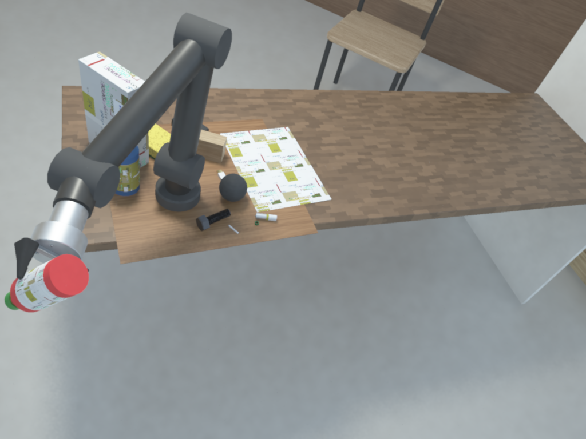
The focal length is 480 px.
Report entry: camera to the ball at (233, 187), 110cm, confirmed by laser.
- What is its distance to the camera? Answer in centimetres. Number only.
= 110
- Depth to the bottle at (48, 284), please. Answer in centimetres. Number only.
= 62.5
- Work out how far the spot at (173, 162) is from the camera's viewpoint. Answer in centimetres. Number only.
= 101.1
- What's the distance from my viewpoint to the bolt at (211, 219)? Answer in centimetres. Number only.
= 107
